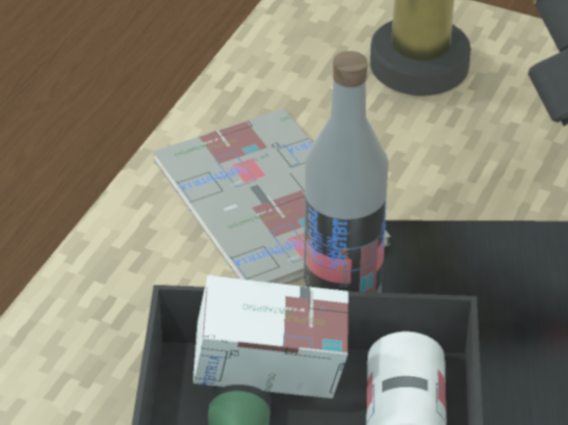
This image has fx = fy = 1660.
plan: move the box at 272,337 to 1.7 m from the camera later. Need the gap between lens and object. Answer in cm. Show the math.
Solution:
Actual span ~ 13.0 cm
Edges: (198, 329), (347, 345)
Apparent span = sqrt((347 - 198)**2 + (345 - 329)**2) = 150 px
Depth = focal length * actual span / apparent span = 1660 * 13.0 / 150 = 143.9 cm
